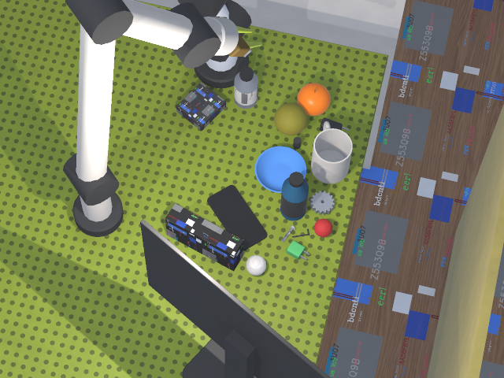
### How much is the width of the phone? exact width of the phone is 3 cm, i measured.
3 cm.

